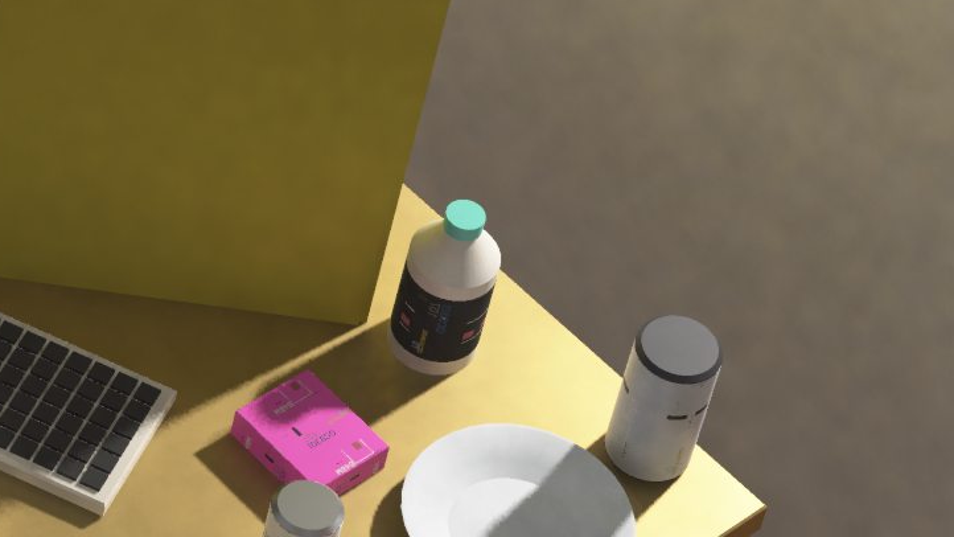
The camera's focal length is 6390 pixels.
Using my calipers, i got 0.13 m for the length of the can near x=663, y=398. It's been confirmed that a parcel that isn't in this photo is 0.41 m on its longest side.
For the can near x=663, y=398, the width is 0.06 m.
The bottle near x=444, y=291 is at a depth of 4.65 m.
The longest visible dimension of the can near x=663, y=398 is 0.13 m.
